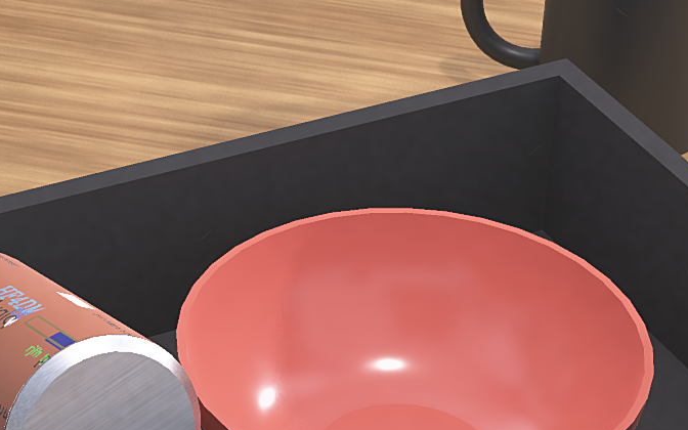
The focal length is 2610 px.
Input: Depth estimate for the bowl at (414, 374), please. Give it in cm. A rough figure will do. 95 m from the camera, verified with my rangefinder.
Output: It looks closer to 95 centimeters, so I'd double-check that 95 m.
